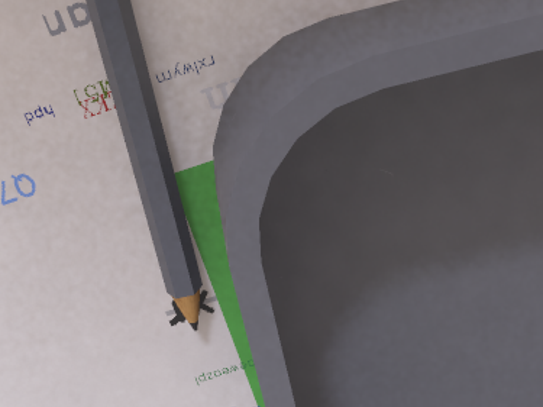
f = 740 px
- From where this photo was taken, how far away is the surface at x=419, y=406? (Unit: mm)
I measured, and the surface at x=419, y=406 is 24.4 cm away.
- 244 mm
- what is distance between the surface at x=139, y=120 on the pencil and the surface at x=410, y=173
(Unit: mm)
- ~78 mm
